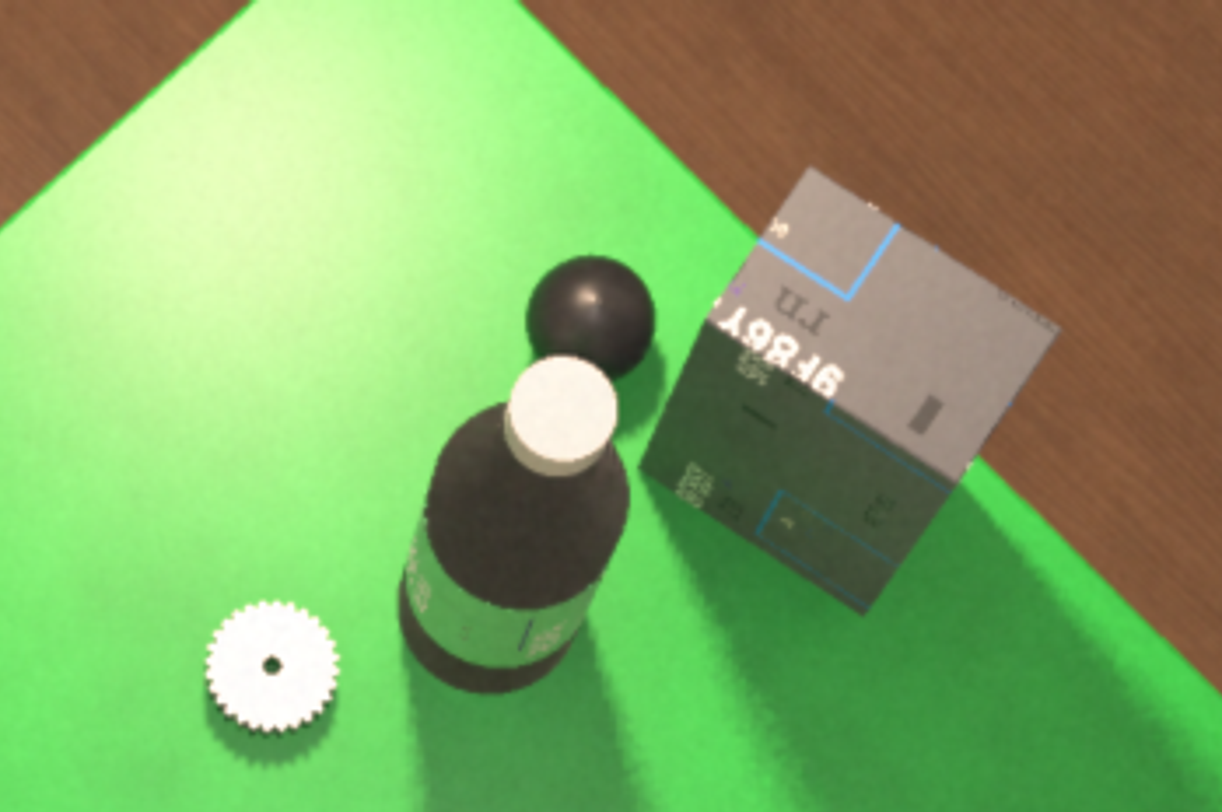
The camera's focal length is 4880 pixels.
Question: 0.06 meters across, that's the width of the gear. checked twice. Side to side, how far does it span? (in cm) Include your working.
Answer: True size ~ 6.0 cm (given)
There's nothing to calculate: the width is 6.0 cm.
